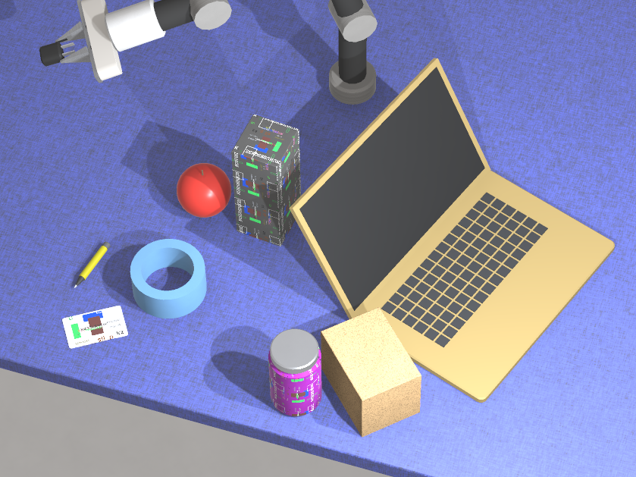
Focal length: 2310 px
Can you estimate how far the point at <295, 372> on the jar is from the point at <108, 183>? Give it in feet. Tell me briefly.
That's roughly 1.7 ft.
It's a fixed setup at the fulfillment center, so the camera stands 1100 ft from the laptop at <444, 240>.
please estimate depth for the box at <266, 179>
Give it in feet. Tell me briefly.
The camera is 10.7 ft from the box at <266, 179>.
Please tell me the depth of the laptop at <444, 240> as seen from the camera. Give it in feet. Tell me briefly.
It looks closer to 11.1 ft, so I'd double-check that 1100 ft.
